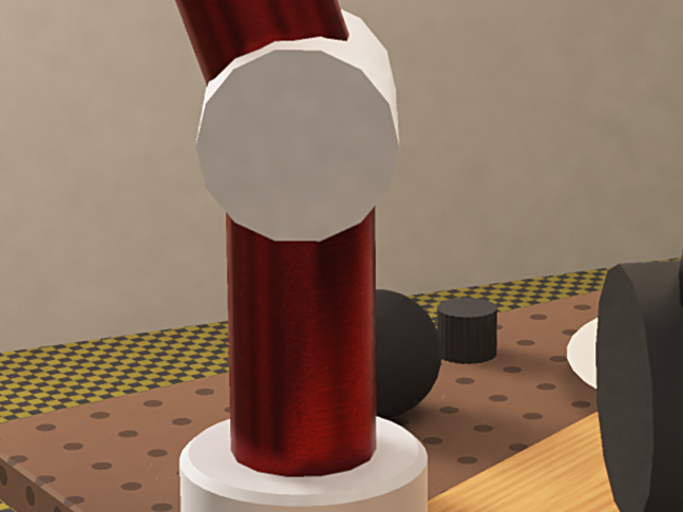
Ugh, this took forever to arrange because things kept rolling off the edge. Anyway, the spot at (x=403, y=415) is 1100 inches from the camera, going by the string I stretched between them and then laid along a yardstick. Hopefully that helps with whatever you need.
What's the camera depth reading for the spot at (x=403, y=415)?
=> It looks closer to 58.2 inches, so I'd double-check that 1100 inches.
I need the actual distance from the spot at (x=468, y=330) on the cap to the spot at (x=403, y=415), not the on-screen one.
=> ~3.4 inches
